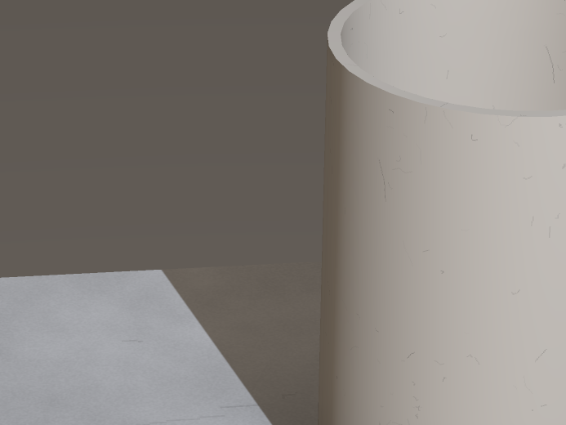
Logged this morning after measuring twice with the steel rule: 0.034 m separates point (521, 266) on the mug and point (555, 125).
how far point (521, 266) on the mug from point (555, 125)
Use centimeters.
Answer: 3.4 centimeters.
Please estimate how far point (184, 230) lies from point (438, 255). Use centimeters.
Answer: 202.4 centimeters.
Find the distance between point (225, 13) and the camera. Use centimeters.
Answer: 309.6 centimeters.
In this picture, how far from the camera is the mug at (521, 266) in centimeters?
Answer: 56.4 centimeters.
